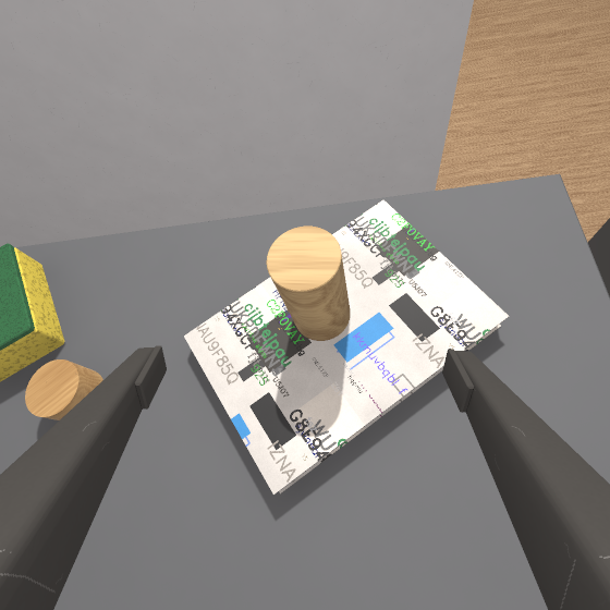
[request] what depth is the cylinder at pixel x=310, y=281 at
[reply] ~21.1 cm
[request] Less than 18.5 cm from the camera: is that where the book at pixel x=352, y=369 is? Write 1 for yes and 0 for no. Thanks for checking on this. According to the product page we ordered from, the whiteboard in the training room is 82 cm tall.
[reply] 0
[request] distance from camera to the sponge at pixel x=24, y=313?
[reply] ~31.6 cm
